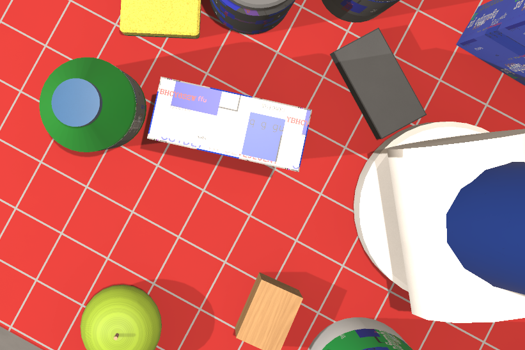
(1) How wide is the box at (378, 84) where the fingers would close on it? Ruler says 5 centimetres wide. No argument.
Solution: It's 5 centimetres, as stated.
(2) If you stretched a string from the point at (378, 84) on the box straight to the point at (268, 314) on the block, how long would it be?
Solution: Straight line: 22.8 centimetres.
